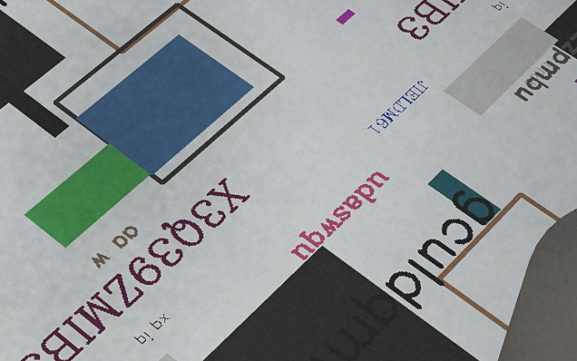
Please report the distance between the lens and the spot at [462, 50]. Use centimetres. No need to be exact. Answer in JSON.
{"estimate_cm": 93}

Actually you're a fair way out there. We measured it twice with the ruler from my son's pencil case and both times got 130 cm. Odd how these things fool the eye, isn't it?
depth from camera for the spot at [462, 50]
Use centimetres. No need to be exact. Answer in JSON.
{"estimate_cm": 130}

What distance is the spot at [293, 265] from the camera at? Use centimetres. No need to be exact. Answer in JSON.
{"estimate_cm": 117}

